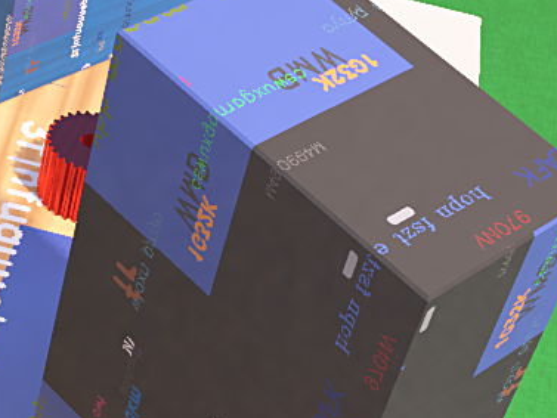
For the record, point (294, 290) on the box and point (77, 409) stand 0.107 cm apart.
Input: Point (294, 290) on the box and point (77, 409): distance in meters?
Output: Roughly 0.107m. The 0.107 cm figure must have the wrong number or unit.
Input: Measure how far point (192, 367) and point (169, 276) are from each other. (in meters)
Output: Around 0.024m.
